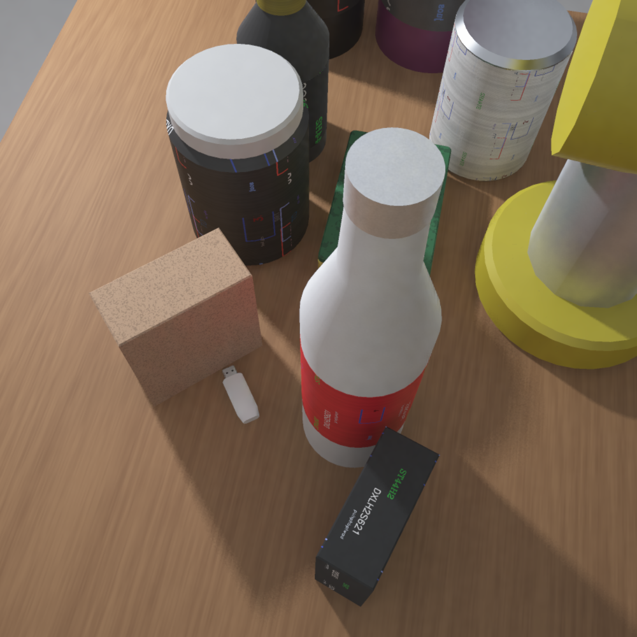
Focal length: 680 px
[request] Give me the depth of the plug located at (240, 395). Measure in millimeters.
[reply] Around 407 millimeters
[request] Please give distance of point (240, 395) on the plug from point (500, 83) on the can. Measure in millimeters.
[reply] Around 244 millimeters
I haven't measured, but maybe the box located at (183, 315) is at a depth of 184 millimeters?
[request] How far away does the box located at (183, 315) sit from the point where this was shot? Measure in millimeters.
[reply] Around 345 millimeters
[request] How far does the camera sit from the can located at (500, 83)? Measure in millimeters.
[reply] Around 408 millimeters
